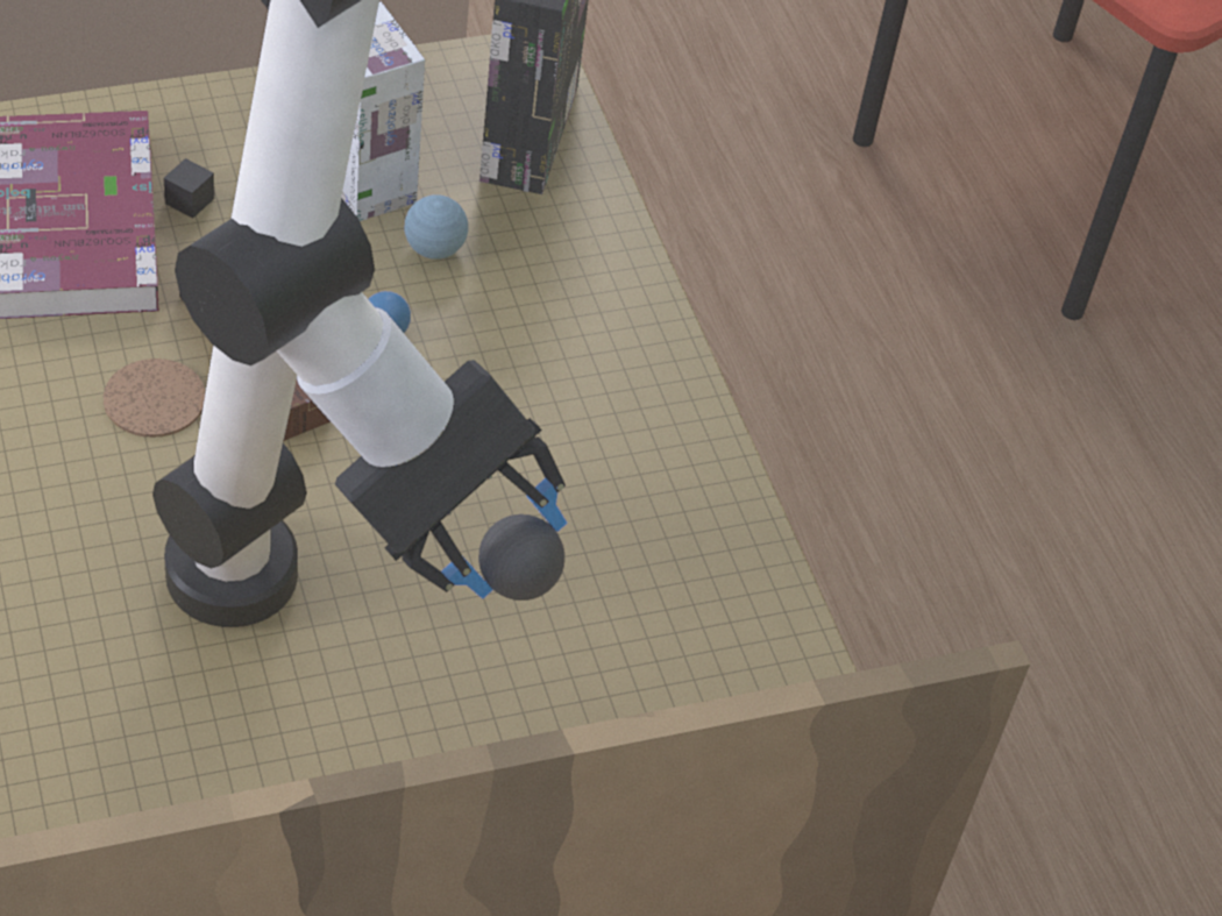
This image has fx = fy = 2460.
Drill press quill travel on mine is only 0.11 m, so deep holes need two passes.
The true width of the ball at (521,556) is 0.05 m.
